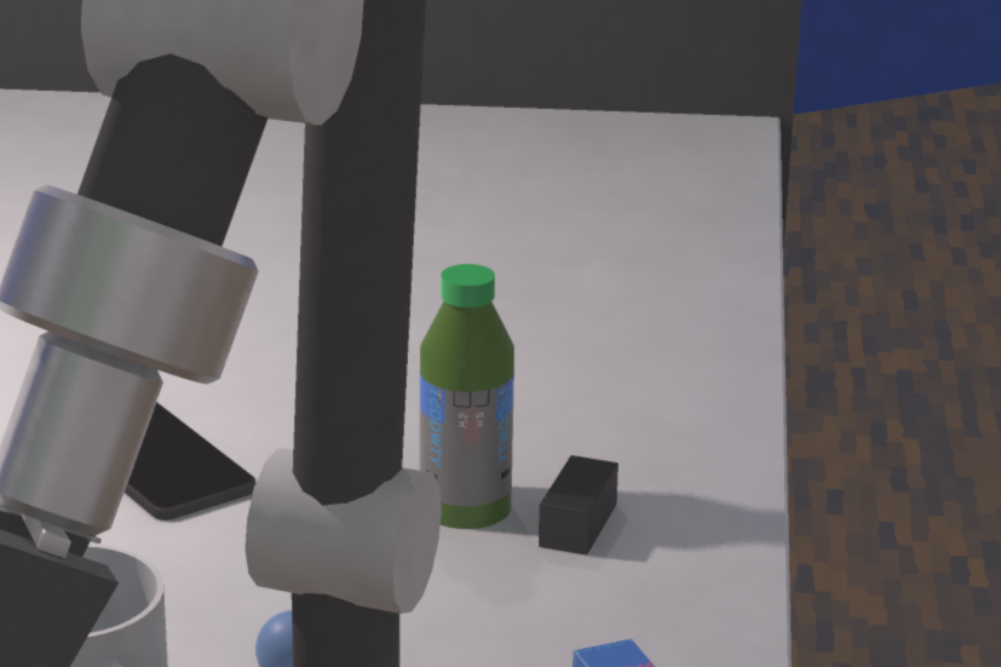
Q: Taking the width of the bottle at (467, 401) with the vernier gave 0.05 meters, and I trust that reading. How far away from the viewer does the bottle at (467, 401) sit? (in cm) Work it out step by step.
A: True size = 5.0 cm, as given
Edge pixels: (420, 396), (512, 396)
Size in the image = 512 − 420 = 92 px
Focal length ≈ 2620 px
Distance from the camera = focal length × true size / size in the image = 2620 × 5.0 / 92 = 142.4 cm
